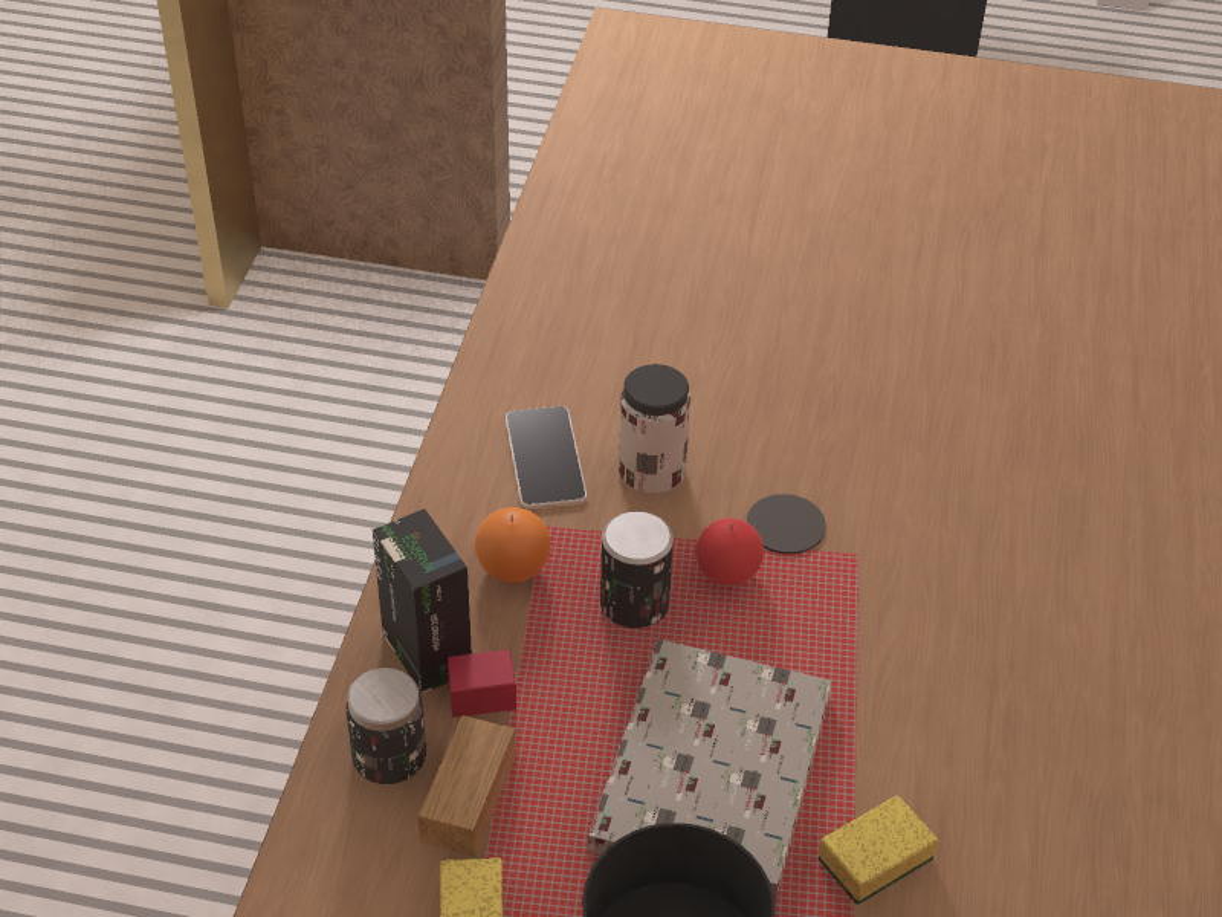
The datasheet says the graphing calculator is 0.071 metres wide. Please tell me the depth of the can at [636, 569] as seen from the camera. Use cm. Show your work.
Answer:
Real span ≈ 7.1 cm
Endpoints: (600, 568), (669, 571)
Span in the image = √((669 - 600)² + (571 - 568)²) = 69 px
Focal length ≈ 1890 px
Distance = focal length × real span / span in the image = 1890 × 7.1 / 69 = 194.5 cm
